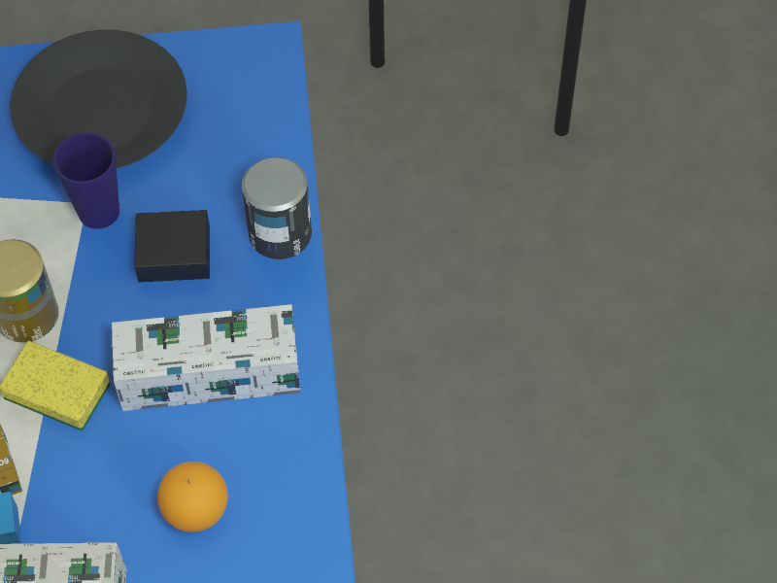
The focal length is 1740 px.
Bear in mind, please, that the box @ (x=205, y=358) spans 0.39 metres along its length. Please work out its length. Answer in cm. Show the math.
Real size = 39.0 cm, as given
So the length is 39.0 cm.
